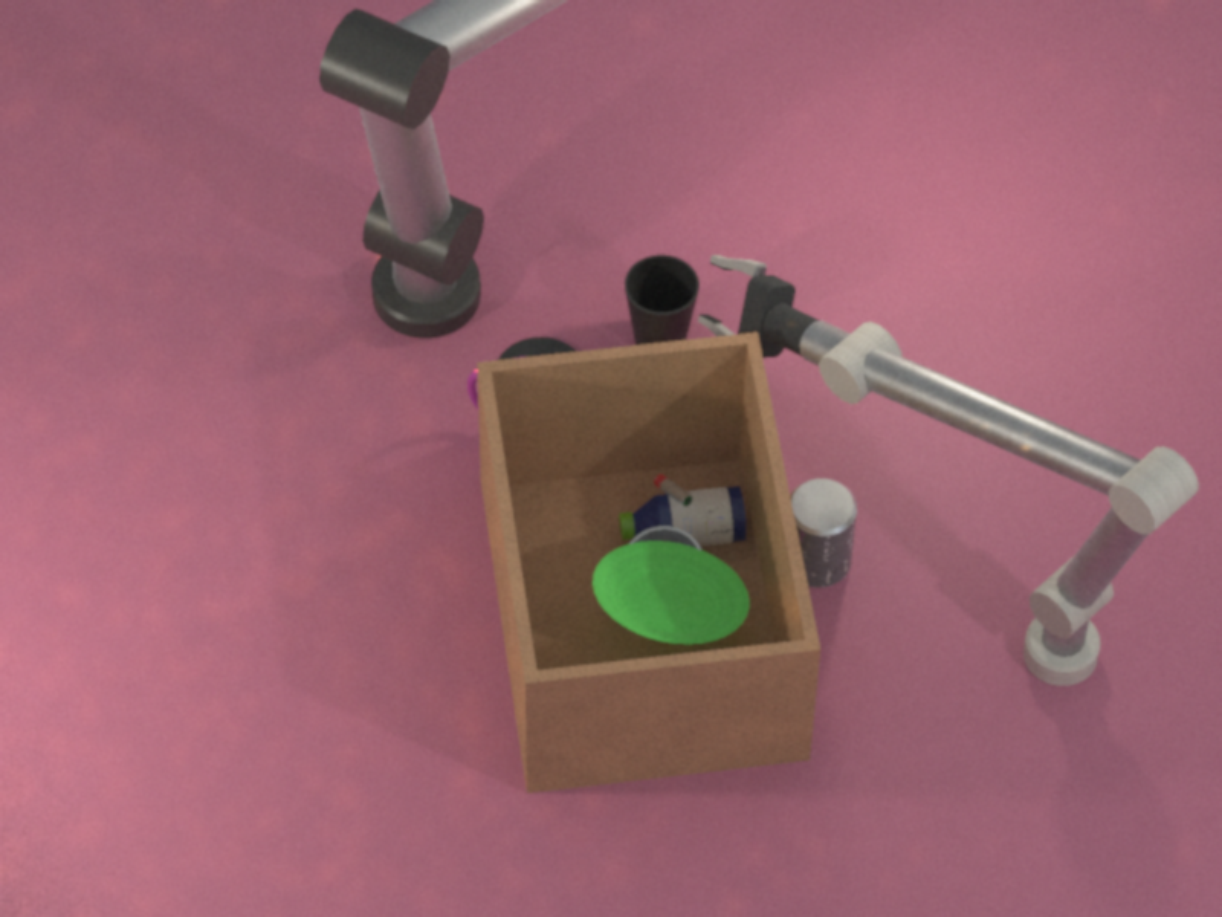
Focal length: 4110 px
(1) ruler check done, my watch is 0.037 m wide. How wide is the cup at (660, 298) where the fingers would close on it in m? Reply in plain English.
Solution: Approximately 0.08 m.
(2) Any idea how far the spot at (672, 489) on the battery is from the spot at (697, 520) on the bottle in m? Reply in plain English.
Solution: Looks like 0.04 m.
